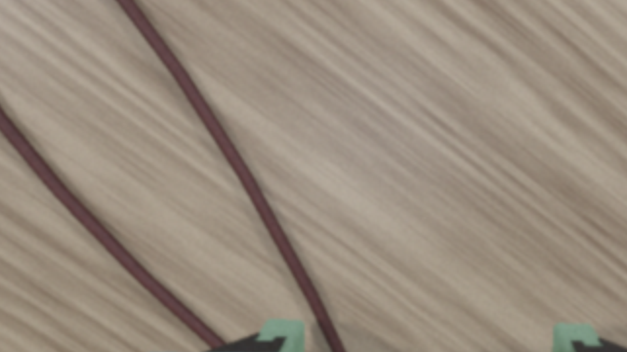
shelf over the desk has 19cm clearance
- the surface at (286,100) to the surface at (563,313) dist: 10.2cm
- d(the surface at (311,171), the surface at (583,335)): 8.4cm
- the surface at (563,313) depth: 17.1cm
